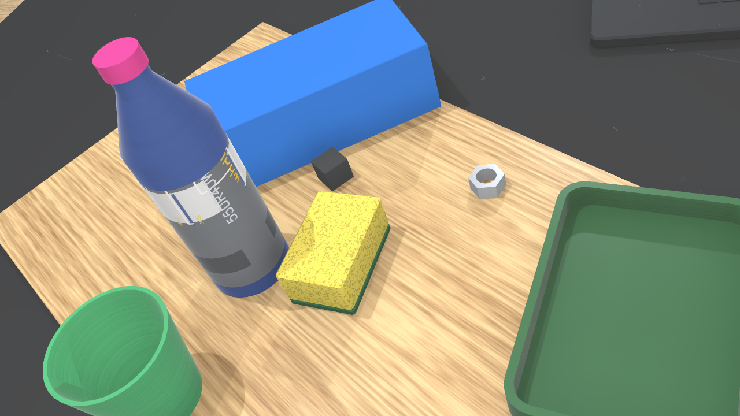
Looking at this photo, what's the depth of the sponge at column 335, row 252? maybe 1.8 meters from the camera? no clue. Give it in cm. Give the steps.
Real size: about 9.4 cm
Endpoints: (310, 306), (356, 195)
Size in the image = sqrt((356 - 310)^2 + (306 - 195)^2) = 120 px
Focal length: about 660 px
Distance from the camera = focal length * real size / size in the image = 660 * 9.4 / 120 = 51.7 cm
